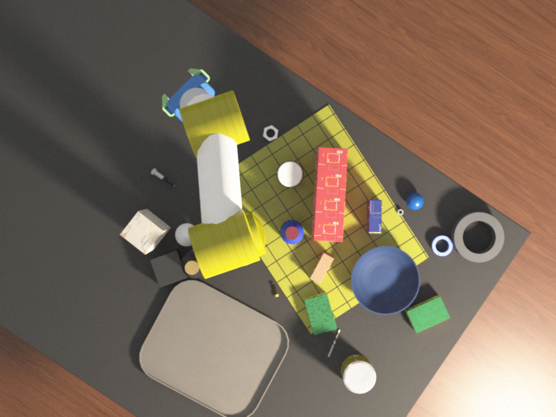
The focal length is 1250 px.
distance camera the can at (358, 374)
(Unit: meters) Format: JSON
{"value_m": 2.81}
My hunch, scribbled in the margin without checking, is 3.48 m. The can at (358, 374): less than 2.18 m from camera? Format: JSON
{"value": false}
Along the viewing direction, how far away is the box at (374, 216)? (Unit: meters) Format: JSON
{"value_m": 2.84}
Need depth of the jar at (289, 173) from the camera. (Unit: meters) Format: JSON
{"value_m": 2.78}
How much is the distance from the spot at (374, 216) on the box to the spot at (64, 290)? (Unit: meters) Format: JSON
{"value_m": 0.74}
